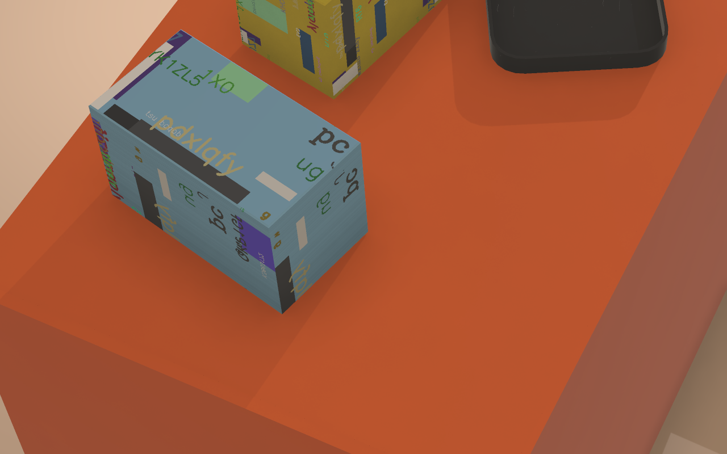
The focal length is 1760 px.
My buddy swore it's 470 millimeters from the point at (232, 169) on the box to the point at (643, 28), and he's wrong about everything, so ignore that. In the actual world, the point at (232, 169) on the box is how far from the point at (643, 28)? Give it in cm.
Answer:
approx 27.9 cm
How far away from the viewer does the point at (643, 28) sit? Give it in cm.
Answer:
That's 101 cm.
